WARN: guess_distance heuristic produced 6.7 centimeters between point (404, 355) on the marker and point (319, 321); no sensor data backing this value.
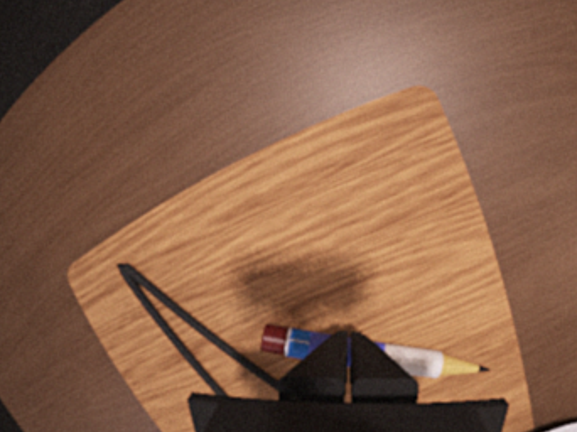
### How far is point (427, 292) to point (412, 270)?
about 1.7 centimeters

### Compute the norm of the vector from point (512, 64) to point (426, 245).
about 12.4 centimeters

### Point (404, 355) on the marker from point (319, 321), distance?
about 5.5 centimeters

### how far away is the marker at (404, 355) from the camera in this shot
about 18.6 centimeters

